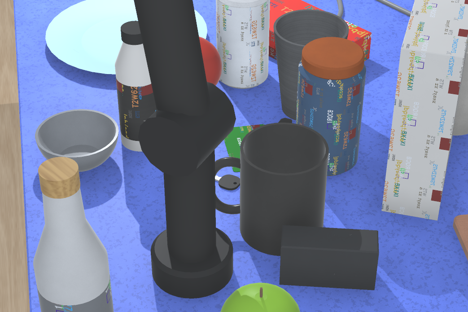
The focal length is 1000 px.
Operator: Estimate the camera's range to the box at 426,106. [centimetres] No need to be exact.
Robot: 99
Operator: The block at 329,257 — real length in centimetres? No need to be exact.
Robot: 9
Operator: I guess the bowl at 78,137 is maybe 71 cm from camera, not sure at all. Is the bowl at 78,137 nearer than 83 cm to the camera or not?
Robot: nope
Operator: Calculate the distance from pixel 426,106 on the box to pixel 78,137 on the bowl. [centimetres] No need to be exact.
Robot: 41
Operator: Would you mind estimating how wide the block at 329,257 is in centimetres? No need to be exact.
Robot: 6
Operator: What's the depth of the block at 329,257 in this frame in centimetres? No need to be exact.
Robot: 97
